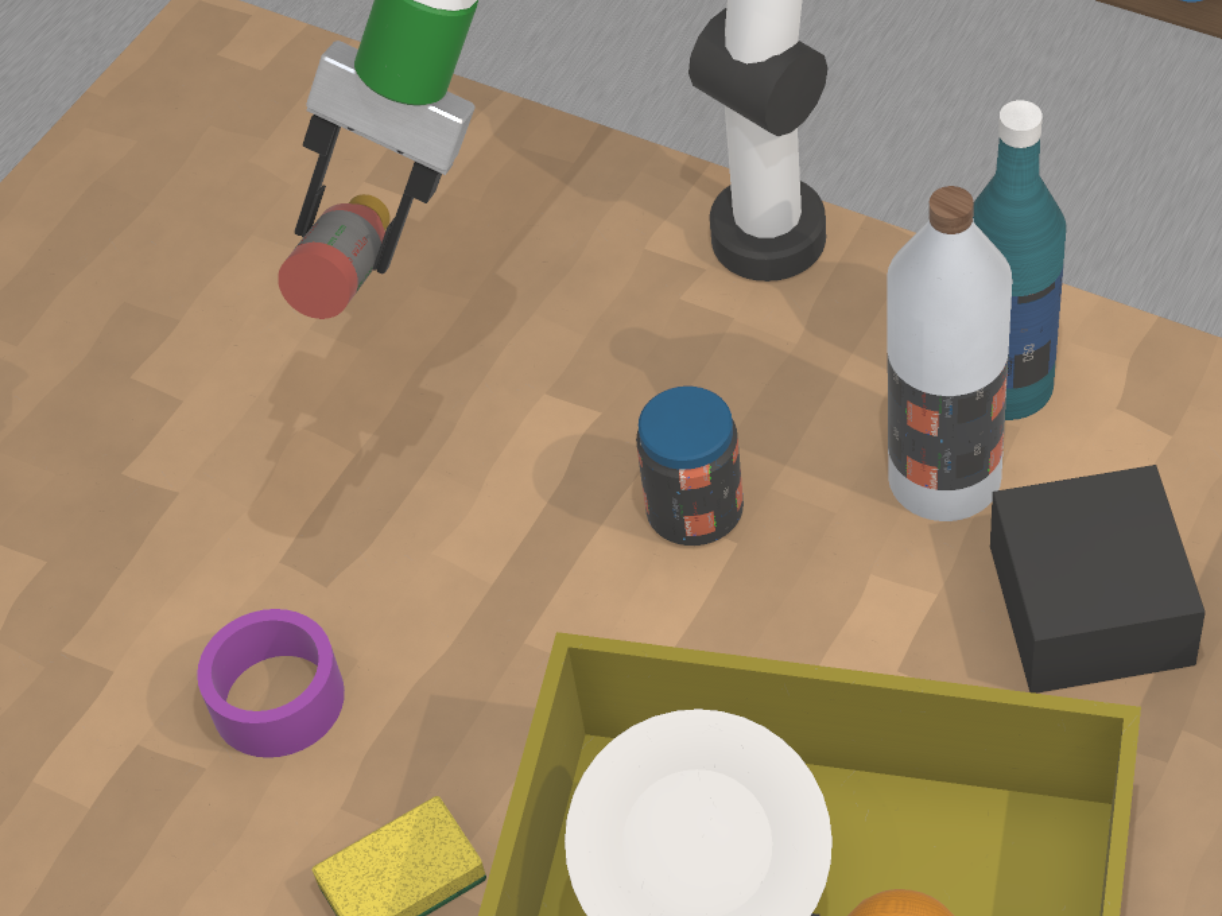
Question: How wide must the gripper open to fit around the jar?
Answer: 7cm

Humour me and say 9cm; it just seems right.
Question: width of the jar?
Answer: 7cm

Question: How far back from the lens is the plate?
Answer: 160cm

